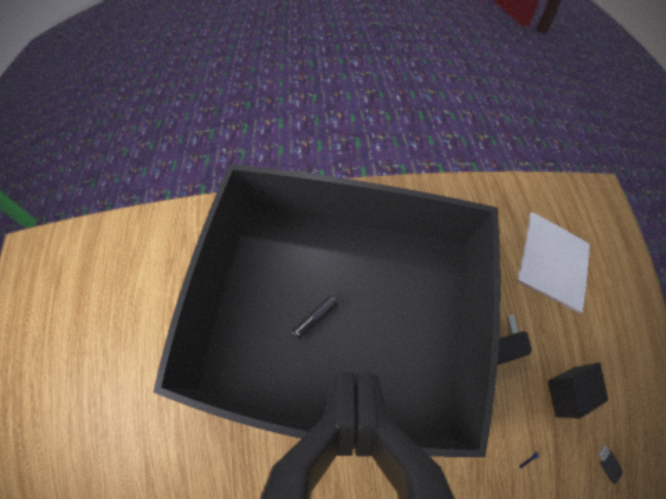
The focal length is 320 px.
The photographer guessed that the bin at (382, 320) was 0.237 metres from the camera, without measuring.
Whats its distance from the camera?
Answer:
The z-distance from the camera to the bin at (382, 320) is 0.265 metres.
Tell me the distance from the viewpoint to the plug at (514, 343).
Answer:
Relative to the camera, the plug at (514, 343) sits at a depth of 0.234 metres.
